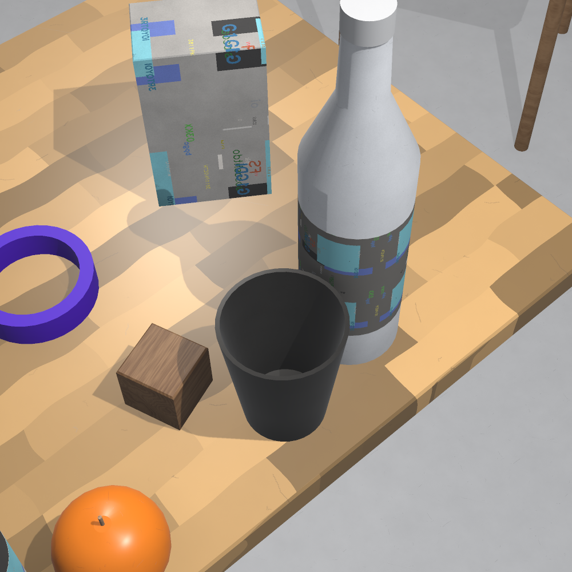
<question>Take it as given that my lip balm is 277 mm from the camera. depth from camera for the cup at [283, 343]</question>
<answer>716 mm</answer>
